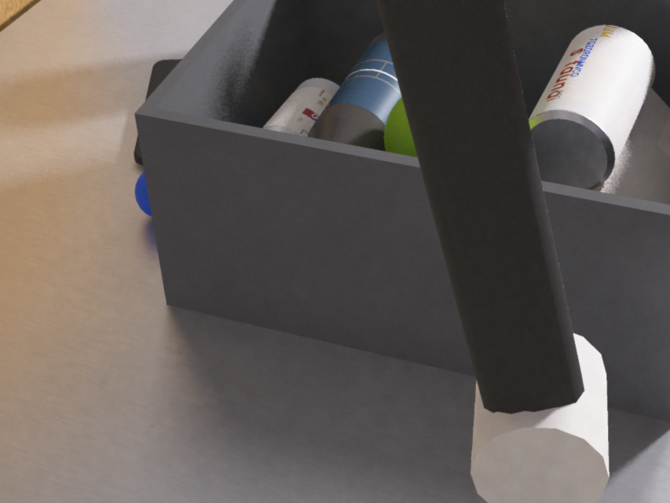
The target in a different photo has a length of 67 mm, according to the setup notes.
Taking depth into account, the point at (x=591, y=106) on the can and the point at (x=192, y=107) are 281 mm apart.
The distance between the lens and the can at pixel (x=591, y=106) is 1059 mm.
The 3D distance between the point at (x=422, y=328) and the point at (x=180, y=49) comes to 482 mm.
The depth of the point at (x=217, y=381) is 1111 mm.
